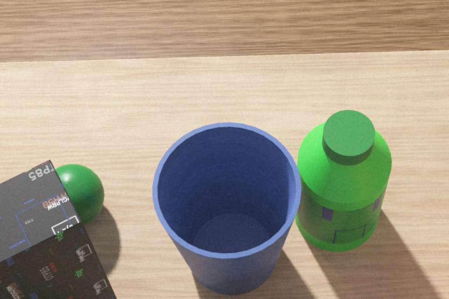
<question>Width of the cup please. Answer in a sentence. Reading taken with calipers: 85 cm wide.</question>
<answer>85 cm can't be right. It looks like about 85 millimetres.</answer>
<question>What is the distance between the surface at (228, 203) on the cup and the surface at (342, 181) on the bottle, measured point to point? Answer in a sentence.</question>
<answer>It comes to 107 millimetres.</answer>
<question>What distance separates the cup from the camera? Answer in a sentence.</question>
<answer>I'd estimate 657 millimetres.</answer>
